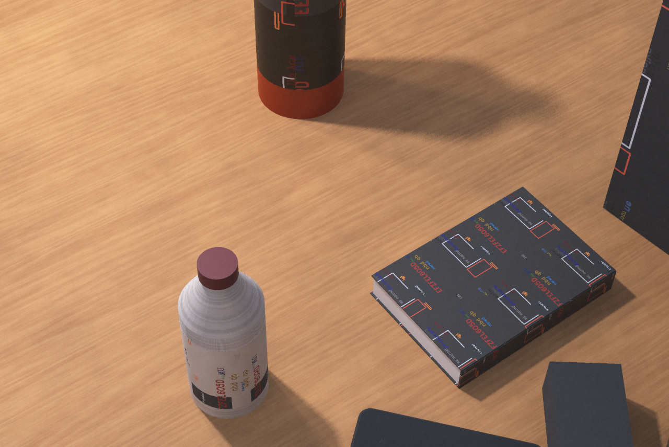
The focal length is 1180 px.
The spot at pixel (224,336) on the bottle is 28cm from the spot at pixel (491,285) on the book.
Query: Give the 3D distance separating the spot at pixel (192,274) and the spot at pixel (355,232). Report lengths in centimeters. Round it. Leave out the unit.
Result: 16
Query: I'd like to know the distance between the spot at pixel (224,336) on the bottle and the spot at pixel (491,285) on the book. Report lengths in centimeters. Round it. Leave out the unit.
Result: 28
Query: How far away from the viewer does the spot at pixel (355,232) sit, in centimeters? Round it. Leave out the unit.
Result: 116
